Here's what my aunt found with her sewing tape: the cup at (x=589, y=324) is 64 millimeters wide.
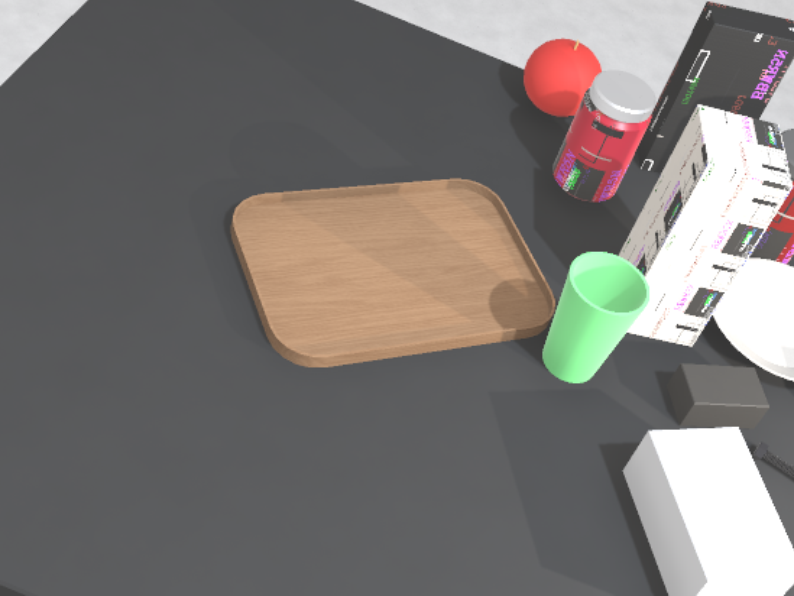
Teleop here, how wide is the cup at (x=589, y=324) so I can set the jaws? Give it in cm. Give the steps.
Actual size = 6.4 cm (given)
So the width is 6.4 cm.
